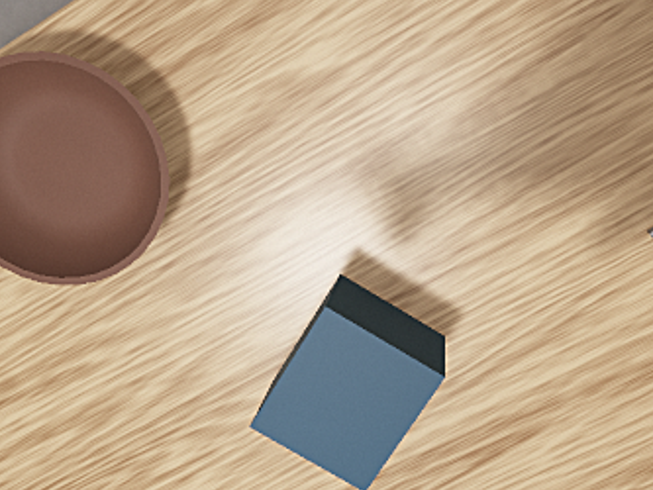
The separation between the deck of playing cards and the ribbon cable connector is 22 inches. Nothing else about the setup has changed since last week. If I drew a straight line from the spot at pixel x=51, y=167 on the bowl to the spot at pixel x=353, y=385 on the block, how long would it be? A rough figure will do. 6 inches
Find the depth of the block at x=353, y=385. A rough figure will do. 10 inches
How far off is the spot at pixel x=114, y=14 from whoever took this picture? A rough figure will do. 10 inches
